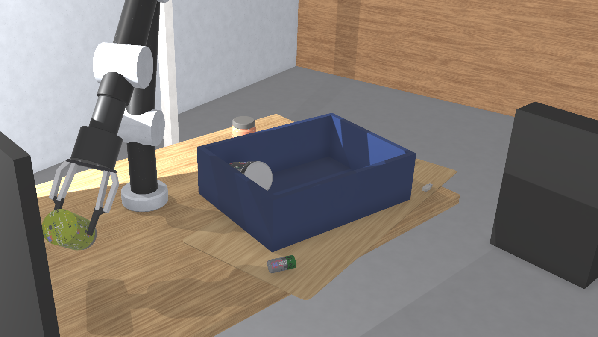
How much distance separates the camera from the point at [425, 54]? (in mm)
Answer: about 4831 mm
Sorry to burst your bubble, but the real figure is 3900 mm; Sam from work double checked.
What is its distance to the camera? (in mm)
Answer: 3900 mm
